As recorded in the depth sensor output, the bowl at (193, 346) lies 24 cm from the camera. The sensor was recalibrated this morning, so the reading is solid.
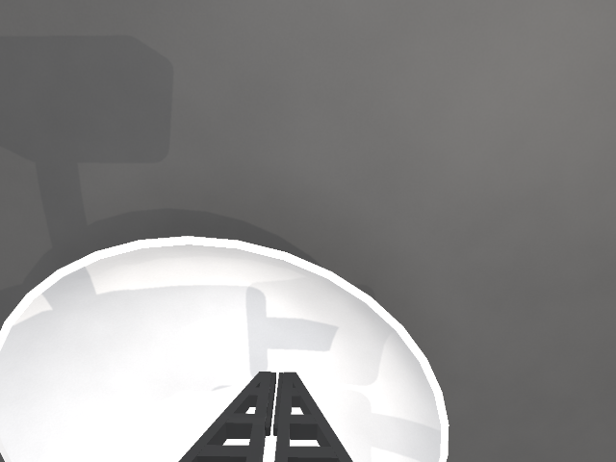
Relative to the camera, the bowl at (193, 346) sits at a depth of 24 cm.
